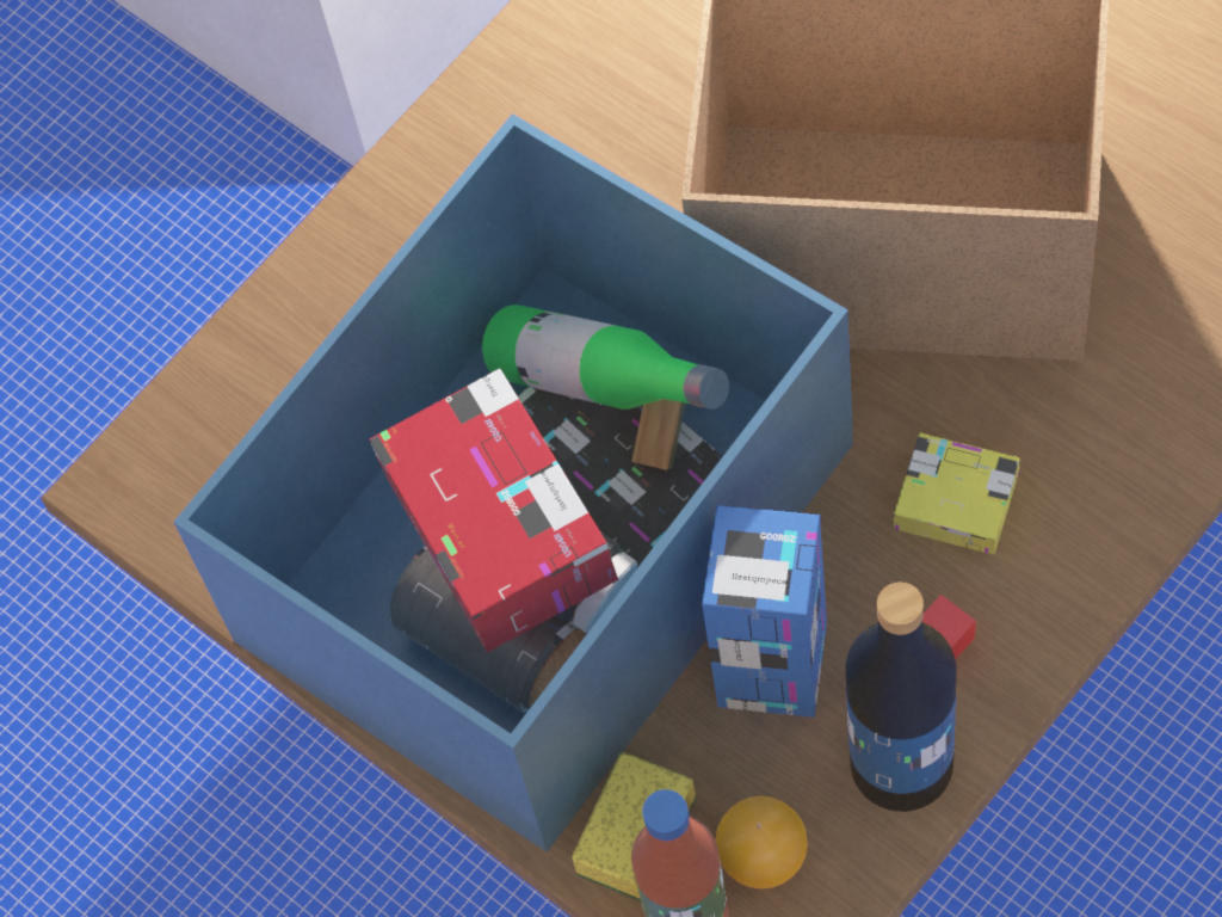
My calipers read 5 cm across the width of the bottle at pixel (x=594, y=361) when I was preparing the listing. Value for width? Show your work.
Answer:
Physical size = 5.0 cm, as given
So the width is 5.0 cm.
